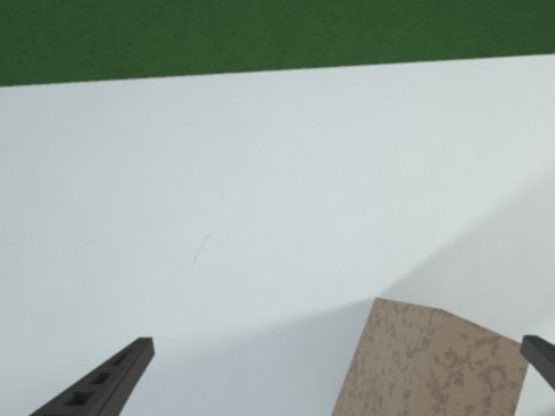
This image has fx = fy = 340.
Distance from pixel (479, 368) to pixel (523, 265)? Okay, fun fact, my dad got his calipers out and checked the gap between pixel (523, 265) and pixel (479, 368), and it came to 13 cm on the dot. 13 cm
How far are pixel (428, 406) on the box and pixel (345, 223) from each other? 11.8 cm
